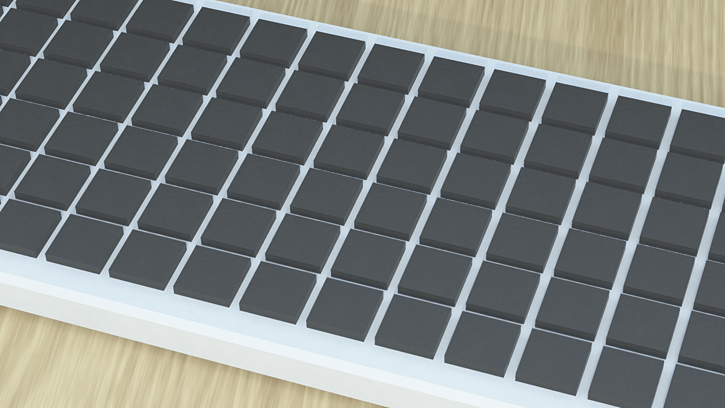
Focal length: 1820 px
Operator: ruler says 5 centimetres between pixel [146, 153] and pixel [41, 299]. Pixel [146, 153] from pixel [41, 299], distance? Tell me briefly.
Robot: Straight-line distance, pixel [146, 153] to pixel [41, 299]: 5 centimetres.
